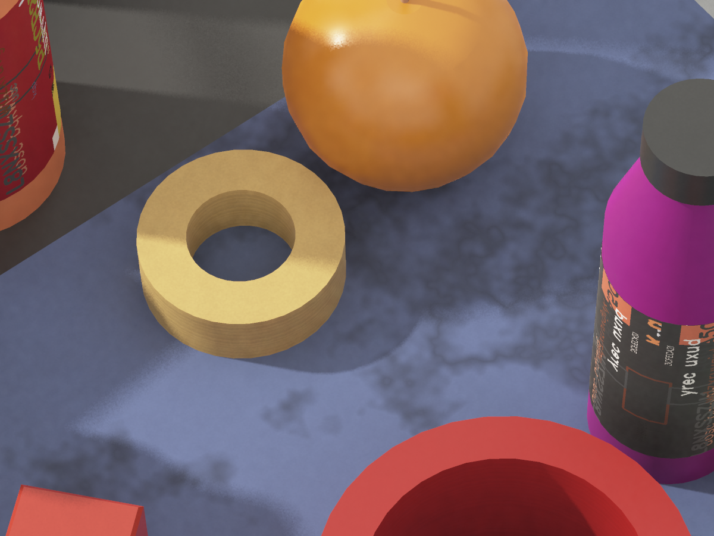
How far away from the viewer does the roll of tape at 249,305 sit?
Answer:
927 millimeters
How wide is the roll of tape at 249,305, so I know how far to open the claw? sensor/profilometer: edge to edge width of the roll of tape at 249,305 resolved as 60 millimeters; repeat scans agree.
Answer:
60 millimeters
